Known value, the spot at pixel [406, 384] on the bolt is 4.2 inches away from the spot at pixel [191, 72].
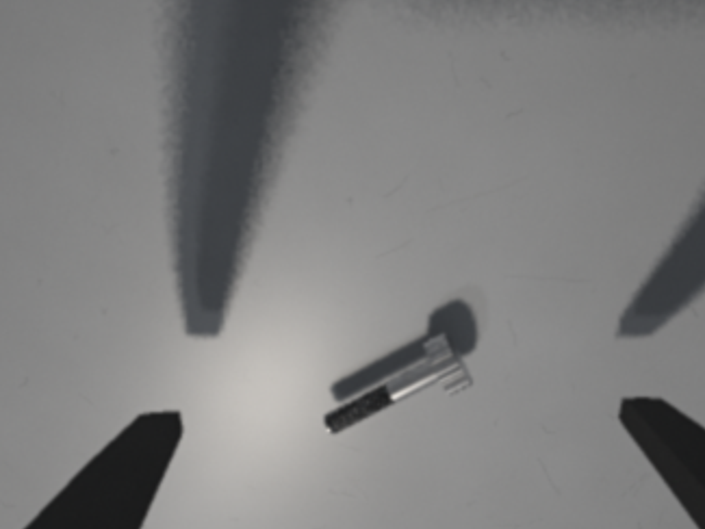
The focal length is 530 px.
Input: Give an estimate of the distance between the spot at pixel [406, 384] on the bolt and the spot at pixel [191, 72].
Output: 4.2 inches
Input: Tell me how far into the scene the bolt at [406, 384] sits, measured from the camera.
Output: 6.4 inches
